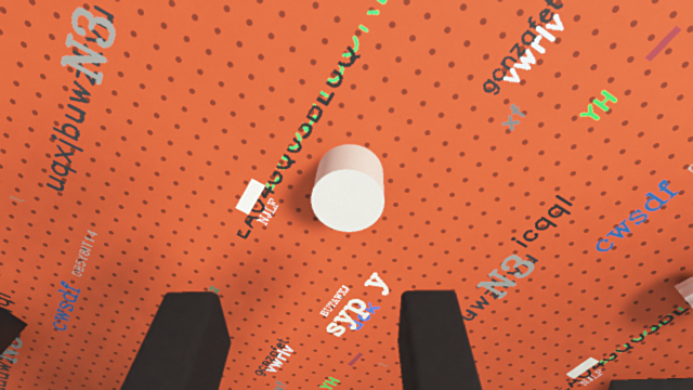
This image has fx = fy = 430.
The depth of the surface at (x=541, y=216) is 17.4 cm.
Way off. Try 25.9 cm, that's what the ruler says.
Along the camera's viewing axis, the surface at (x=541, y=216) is 25.9 cm out.
